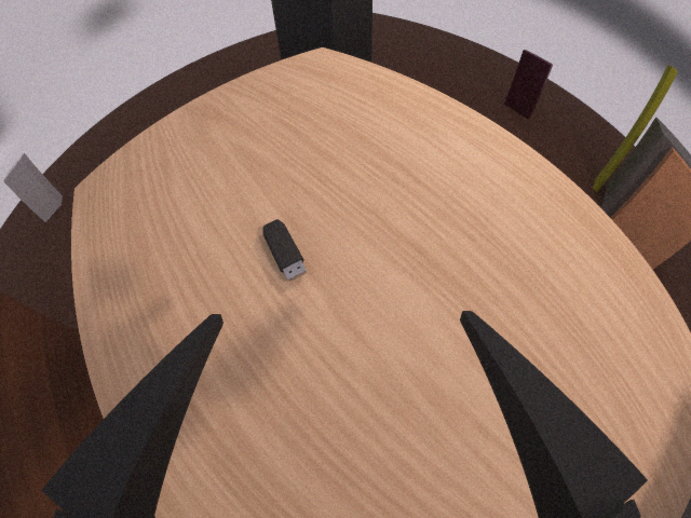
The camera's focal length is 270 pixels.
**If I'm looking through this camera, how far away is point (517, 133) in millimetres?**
Roughly 1682 mm.

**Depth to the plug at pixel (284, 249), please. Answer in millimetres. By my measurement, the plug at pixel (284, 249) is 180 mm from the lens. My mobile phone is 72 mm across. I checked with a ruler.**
180 mm.

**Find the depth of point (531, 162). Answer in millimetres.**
Roughly 235 mm.

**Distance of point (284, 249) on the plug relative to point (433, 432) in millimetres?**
Roughly 151 mm.

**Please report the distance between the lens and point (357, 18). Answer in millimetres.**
Roughly 784 mm.

